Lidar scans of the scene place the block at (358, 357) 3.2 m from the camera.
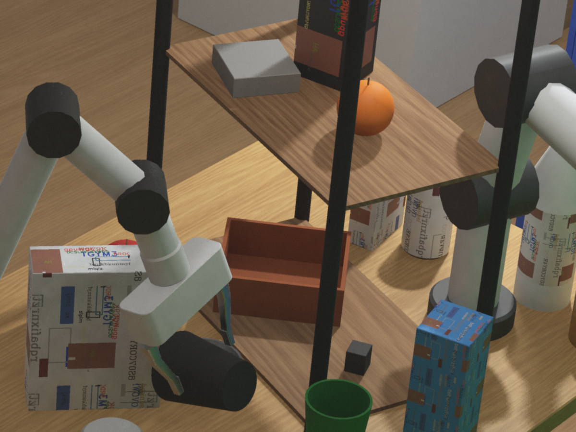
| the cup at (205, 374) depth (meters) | 2.95 |
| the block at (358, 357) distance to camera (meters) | 3.2 |
